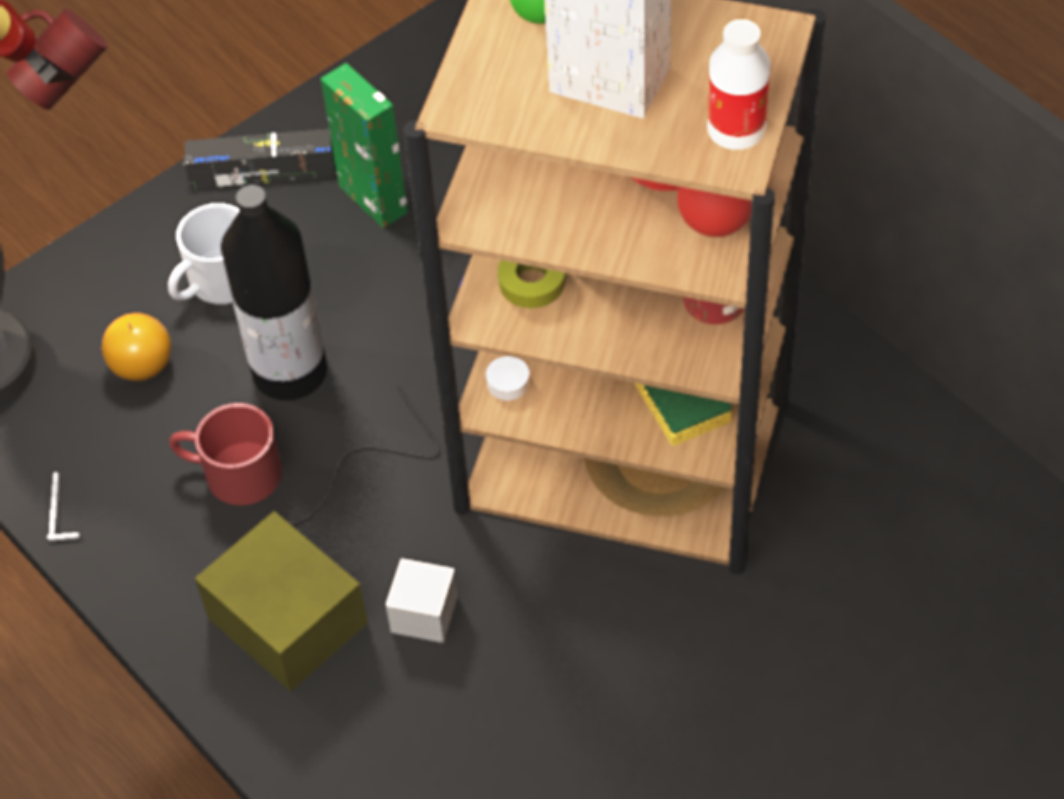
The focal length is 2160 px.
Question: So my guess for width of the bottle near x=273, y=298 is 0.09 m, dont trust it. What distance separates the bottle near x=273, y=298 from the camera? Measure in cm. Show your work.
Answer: Physical size ≈ 8.6 cm
Edge pixels: (233, 302), (310, 282)
Apparent size = √((310 − 233)² + (302 − 282)²) = 80 px
Depth = focal length × physical size ÷ apparent size = 2160 × 8.6 ÷ 80 = 232.2 cm
